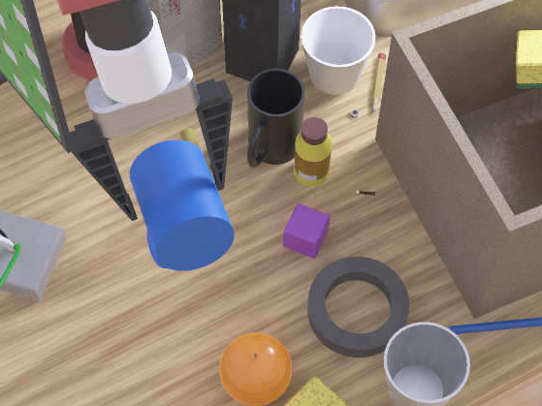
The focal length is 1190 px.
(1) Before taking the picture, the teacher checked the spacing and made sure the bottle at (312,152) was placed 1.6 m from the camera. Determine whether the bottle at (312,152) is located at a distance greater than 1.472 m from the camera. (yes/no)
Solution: yes
